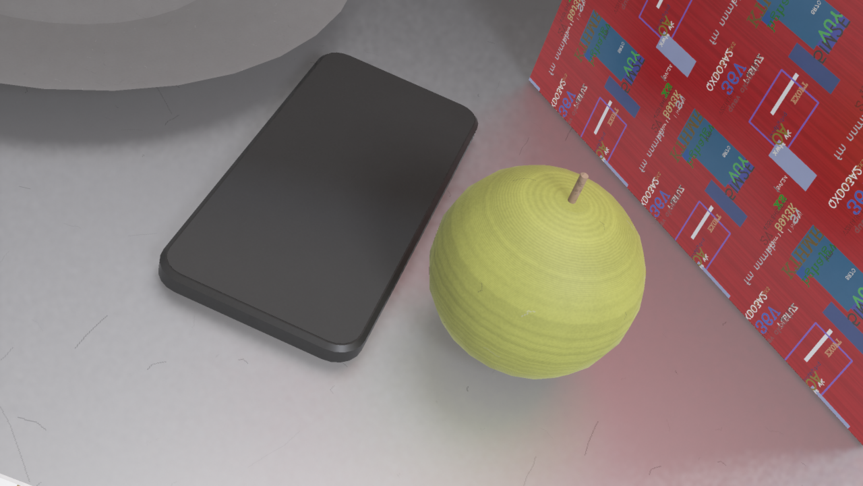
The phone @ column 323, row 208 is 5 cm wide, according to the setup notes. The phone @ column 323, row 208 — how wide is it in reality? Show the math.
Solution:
Real size: about 5.0 cm (given)
Answer: 5.0 cm
